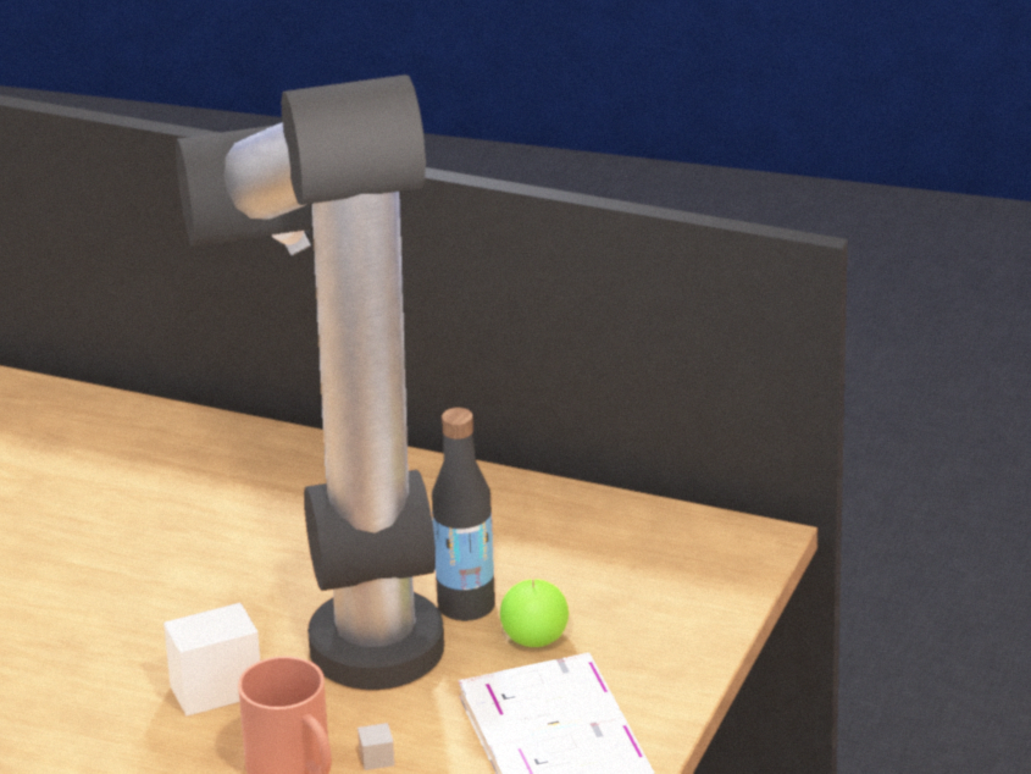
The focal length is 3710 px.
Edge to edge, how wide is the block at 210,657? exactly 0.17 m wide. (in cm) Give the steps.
Actual span ~ 17.0 cm (given)
So the width is 17.0 cm.
